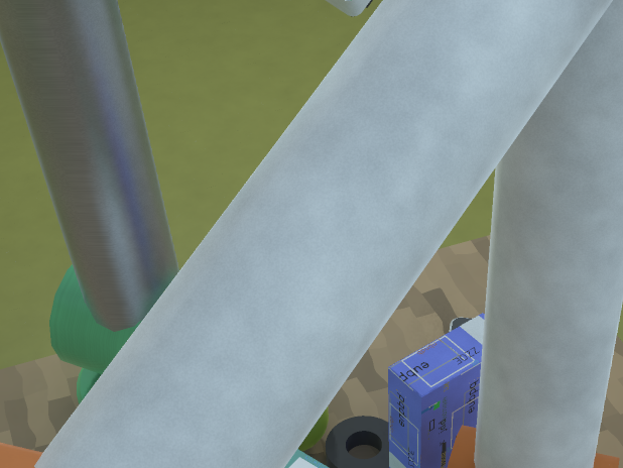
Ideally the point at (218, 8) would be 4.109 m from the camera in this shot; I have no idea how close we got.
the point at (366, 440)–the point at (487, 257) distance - 0.285 m.
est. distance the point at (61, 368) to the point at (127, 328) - 0.19 m.
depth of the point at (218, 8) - 3.388 m.
